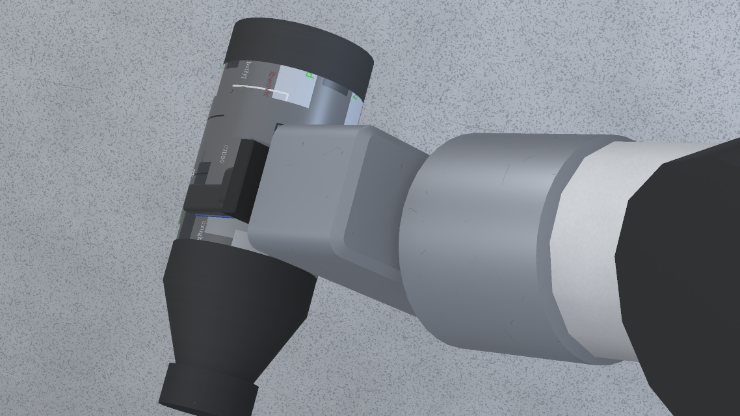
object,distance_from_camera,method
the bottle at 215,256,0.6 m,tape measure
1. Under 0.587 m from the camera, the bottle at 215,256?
no
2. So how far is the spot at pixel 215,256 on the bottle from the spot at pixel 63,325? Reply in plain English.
It comes to 0.744 m.
